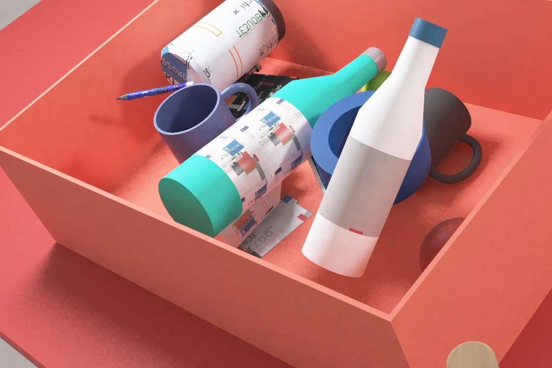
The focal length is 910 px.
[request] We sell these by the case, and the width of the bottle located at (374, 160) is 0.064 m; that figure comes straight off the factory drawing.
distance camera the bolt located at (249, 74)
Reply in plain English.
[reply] Relative to the camera, the bolt located at (249, 74) sits at a depth of 1.303 m.
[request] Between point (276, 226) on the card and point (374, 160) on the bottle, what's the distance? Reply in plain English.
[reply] The Euclidean distance from point (276, 226) on the card to point (374, 160) on the bottle measures 0.307 m.
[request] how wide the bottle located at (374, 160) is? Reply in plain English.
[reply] The span of the bottle located at (374, 160) from edge to edge is 0.064 m.
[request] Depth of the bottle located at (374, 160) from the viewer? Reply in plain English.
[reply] The camera sees the bottle located at (374, 160) at a depth of 0.85 m.
